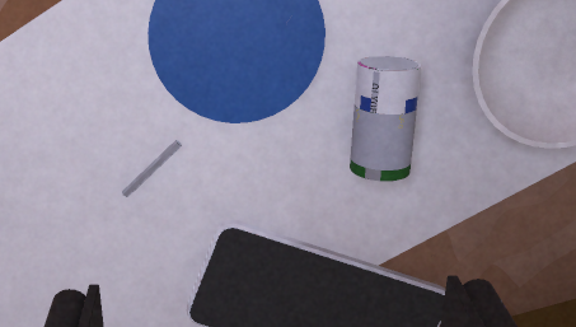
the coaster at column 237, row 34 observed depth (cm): 37
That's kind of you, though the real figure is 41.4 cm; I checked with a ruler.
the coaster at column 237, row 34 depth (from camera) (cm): 41.4
